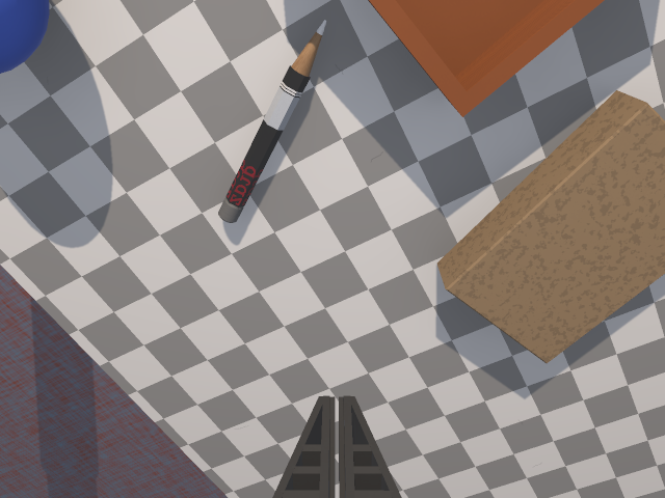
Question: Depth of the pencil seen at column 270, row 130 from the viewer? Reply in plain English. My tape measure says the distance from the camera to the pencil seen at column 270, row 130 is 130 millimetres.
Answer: The stated value is 130 millimetres.

